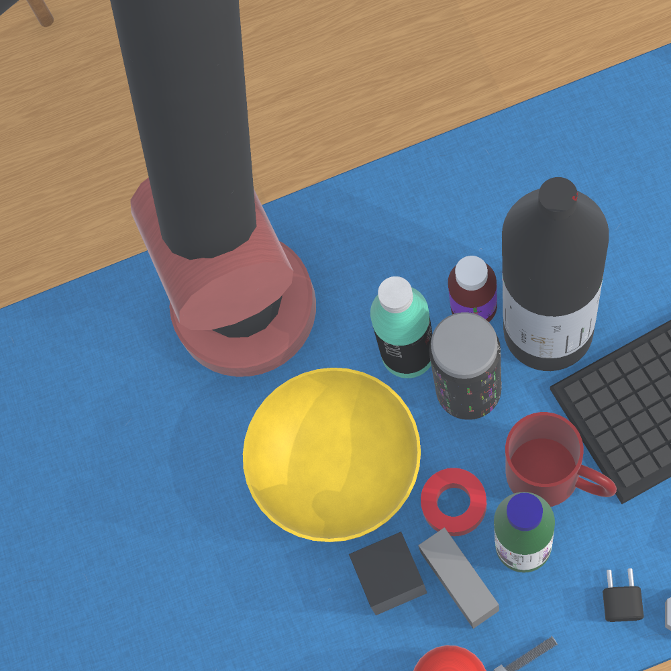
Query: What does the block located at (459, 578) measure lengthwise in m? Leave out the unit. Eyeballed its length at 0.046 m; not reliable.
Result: 0.088
